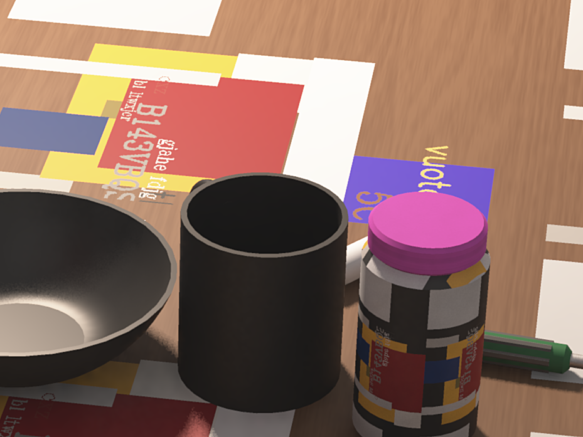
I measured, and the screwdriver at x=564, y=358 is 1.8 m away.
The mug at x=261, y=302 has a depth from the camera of 1.7 m.
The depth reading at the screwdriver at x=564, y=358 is 1.8 m.
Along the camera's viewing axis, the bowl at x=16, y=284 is 1.9 m out.
